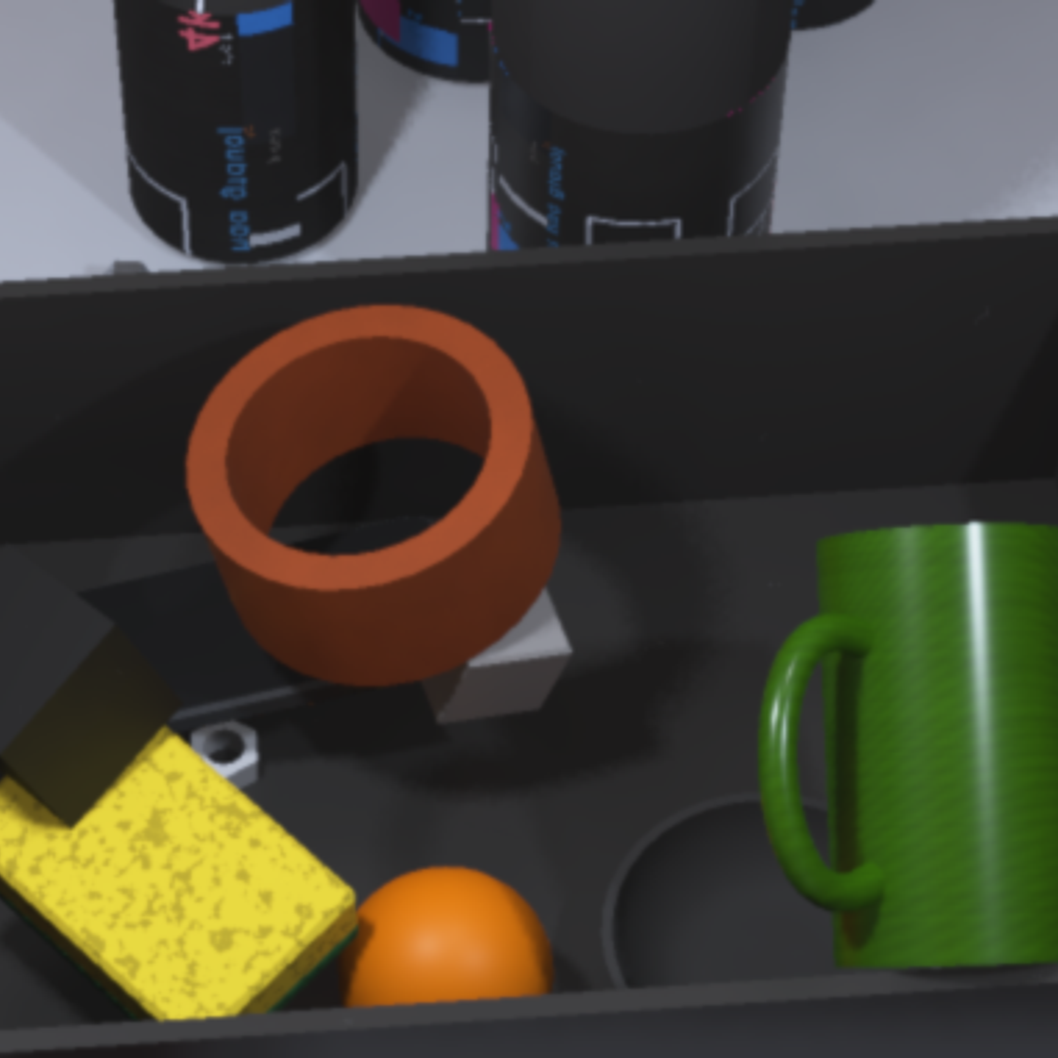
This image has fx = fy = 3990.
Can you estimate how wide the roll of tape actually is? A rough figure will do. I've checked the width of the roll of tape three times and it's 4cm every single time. 4cm
